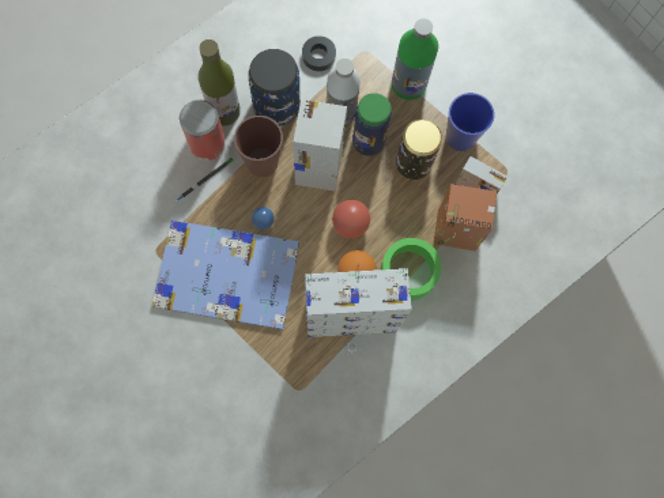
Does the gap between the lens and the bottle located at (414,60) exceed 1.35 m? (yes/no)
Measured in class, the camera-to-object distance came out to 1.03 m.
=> no
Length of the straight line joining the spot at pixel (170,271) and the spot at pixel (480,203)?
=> Straight line: 0.42 m.
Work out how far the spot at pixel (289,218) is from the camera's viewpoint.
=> The depth is 1.08 m.
